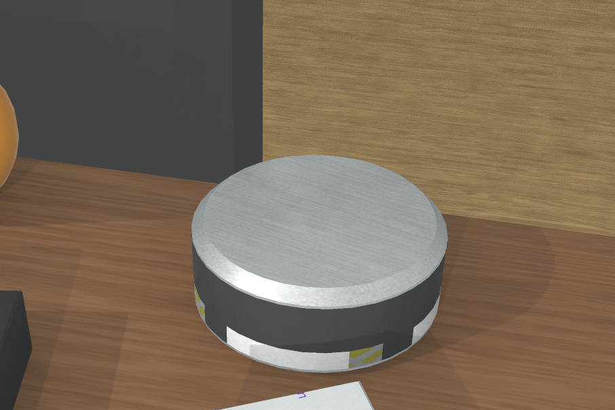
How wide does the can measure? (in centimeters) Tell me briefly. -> Close to 8.1 cm.
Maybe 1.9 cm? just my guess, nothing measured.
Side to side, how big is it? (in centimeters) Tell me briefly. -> I'd estimate 8.1 cm.
